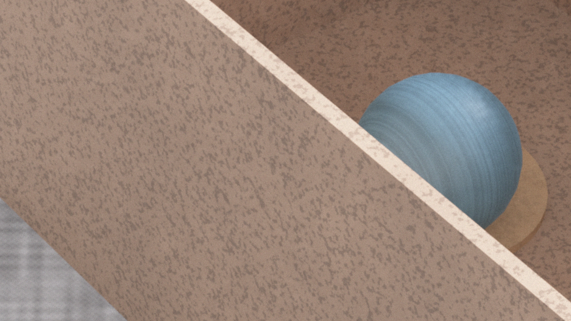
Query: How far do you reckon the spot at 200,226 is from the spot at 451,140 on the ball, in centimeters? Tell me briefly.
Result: 11.3 centimetres
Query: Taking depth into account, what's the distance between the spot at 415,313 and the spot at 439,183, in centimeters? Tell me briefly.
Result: Straight line: 16 centimetres.
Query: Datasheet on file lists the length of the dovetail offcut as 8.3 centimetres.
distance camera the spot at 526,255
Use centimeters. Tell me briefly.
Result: 109.9 centimetres from the camera.
